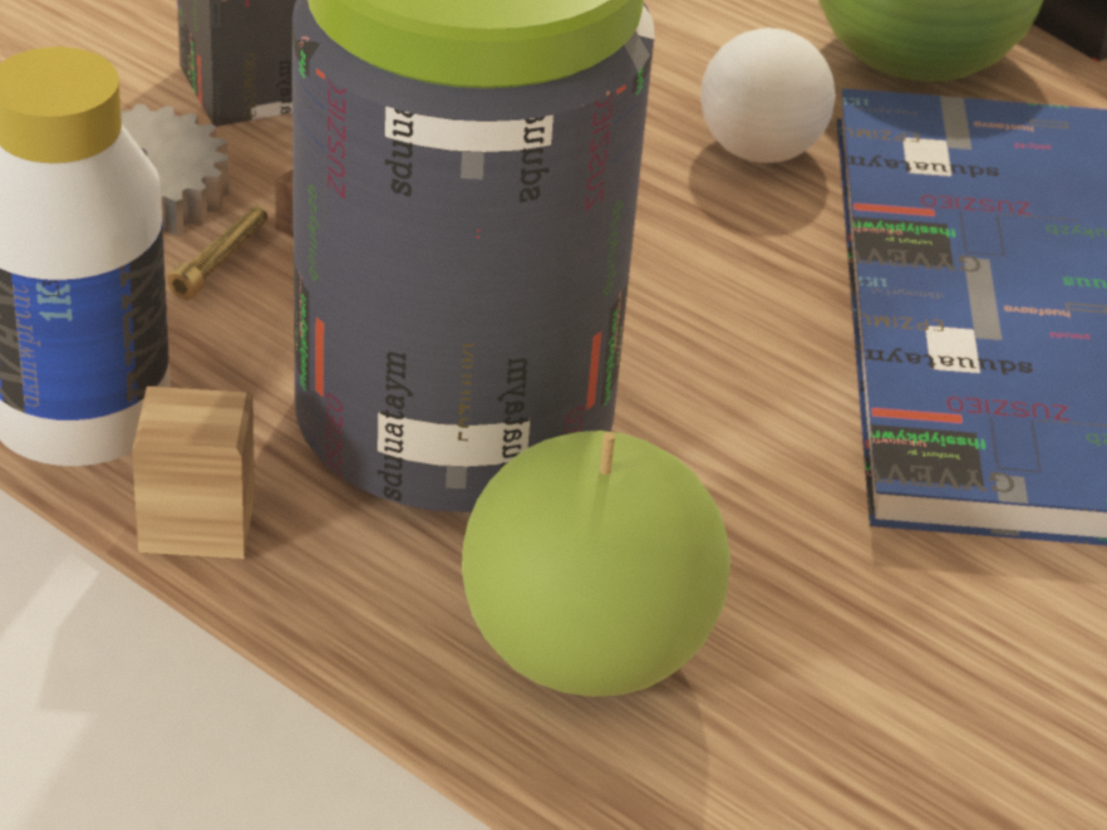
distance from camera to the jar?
It's roughly 51.7 centimeters from the lens.
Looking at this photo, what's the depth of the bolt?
Maybe 65 centimeters.
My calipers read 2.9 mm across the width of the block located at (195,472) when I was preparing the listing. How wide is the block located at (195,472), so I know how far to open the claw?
2.9 mm can't be right. It looks like about 2.9 centimeters.
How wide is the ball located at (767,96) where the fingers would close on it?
3.9 centimeters, roughly.
